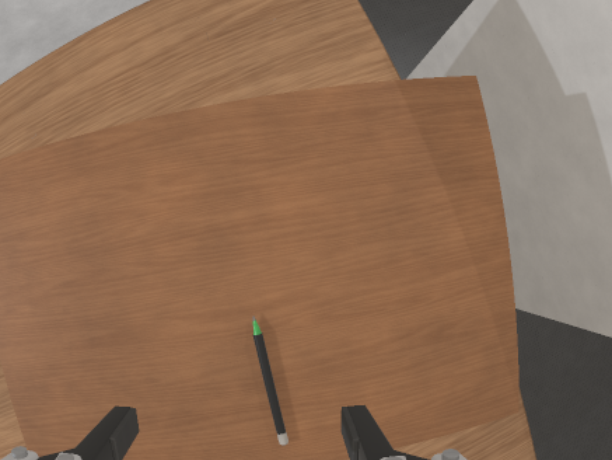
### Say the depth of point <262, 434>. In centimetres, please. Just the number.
30.2

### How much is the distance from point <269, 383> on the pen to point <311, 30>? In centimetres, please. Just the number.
27

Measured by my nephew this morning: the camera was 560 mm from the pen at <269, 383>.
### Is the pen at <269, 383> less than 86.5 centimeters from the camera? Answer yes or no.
Yes.

